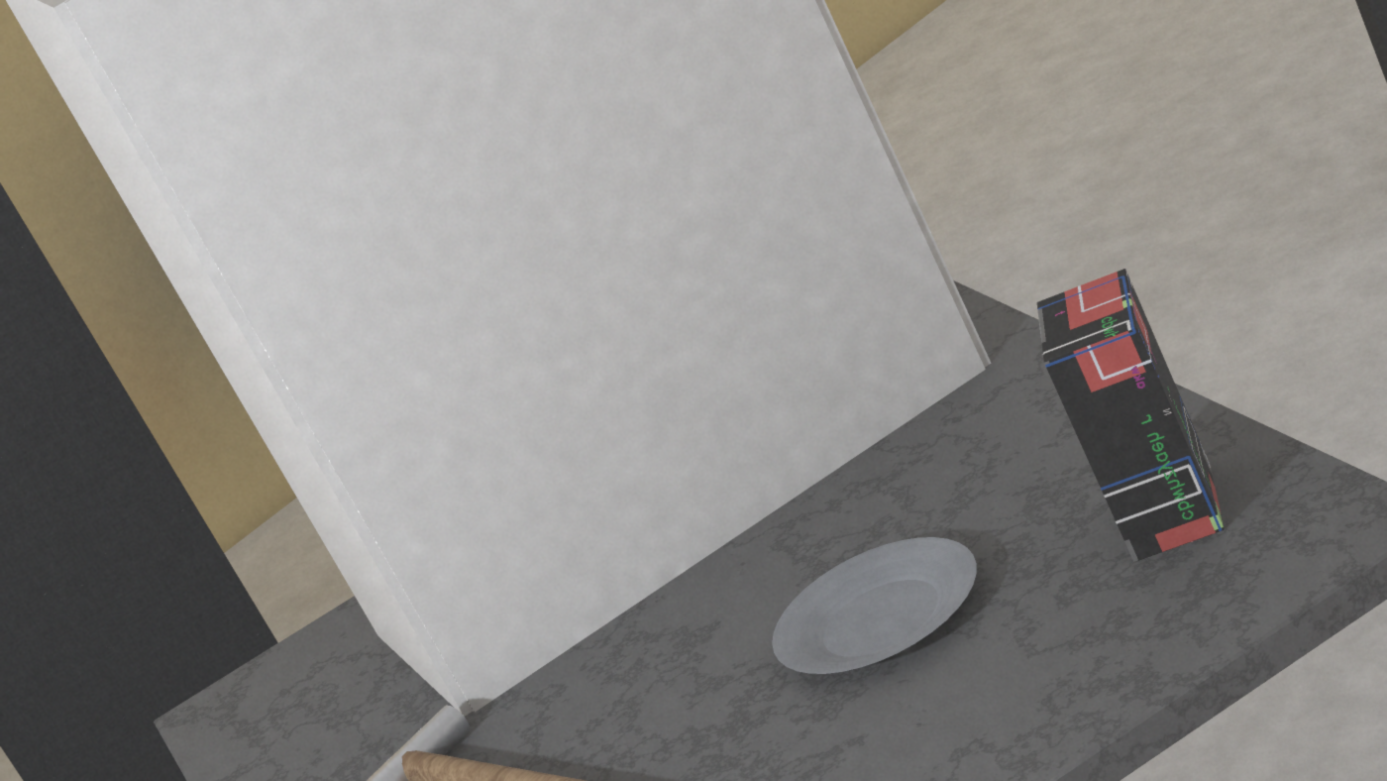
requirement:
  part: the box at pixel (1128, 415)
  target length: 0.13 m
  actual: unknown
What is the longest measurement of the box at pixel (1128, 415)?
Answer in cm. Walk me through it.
Depth ≈ 196.2 cm
Edge pixels: (1073, 288), (1183, 544)
Apparent size = √((1183 − 1073)² + (544 − 288)²) = 279 px
Focal length ≈ 2880 px
Actual size = depth × apparent size ÷ focal length = 196.2 × 279 ÷ 2880 = 19.0 cm
